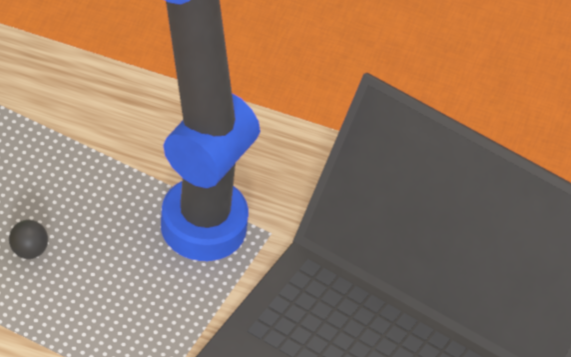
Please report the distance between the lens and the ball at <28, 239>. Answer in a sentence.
The depth is 12.9 feet.
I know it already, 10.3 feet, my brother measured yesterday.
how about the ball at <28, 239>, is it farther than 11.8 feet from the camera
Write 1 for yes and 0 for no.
0
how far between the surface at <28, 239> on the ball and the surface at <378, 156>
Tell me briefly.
0.9 feet
